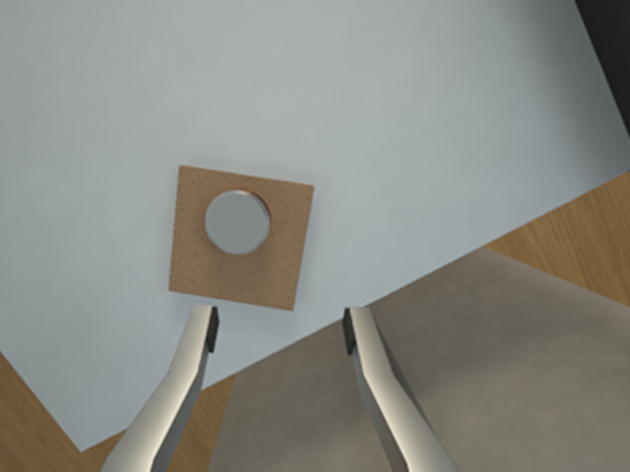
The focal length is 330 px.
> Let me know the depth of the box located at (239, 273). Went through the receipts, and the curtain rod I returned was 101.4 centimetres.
46.6 centimetres
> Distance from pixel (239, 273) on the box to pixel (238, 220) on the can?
9 centimetres
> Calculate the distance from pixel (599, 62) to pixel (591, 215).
105 centimetres
